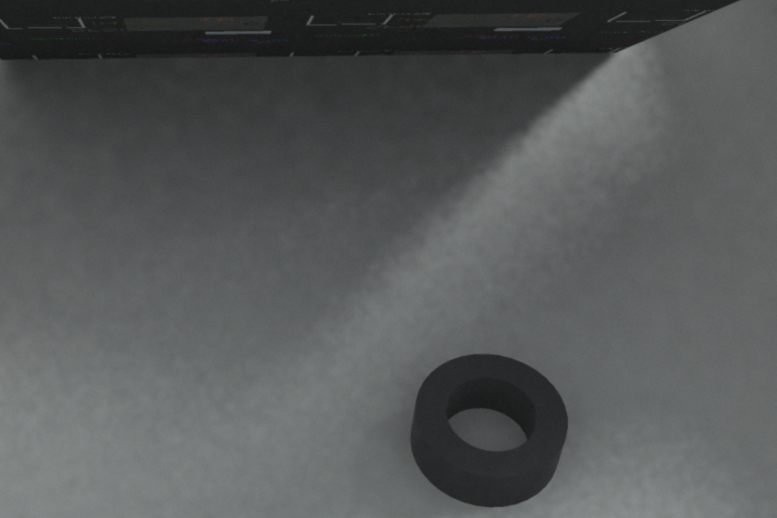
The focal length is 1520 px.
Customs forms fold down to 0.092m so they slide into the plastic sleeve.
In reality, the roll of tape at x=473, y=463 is 0.052m wide.
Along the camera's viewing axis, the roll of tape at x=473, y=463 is 0.526m out.
